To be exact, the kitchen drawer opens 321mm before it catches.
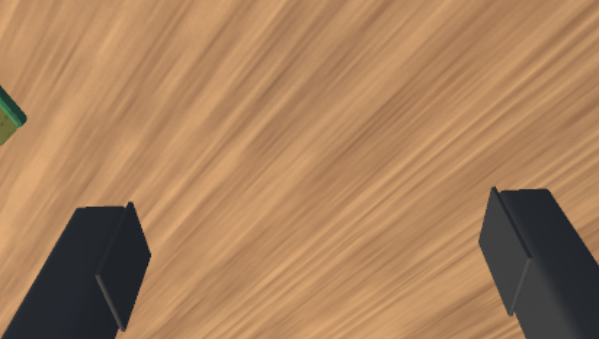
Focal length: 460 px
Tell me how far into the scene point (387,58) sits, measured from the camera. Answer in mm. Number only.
159
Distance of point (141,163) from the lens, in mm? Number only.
190
